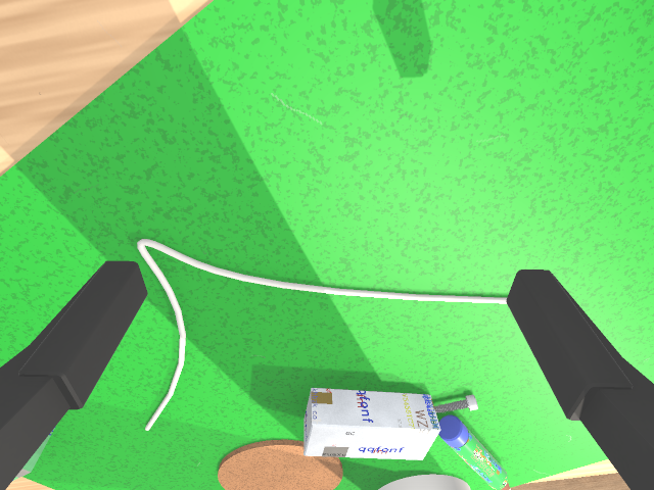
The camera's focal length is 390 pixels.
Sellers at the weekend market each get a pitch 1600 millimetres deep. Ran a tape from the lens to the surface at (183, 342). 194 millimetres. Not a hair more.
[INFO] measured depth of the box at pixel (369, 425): 211 millimetres
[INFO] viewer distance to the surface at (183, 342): 194 millimetres
